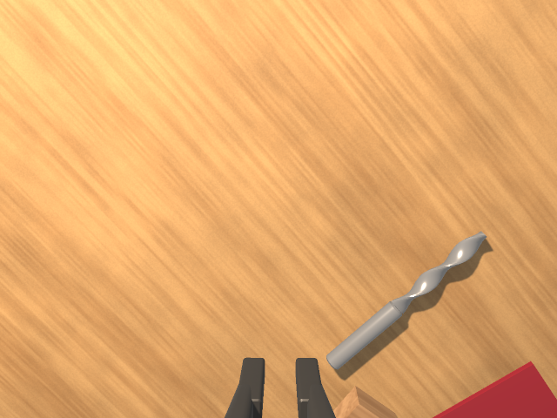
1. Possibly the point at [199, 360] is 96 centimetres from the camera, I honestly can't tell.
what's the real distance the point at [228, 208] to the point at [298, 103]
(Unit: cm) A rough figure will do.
6 centimetres.
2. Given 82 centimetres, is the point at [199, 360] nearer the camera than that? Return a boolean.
True
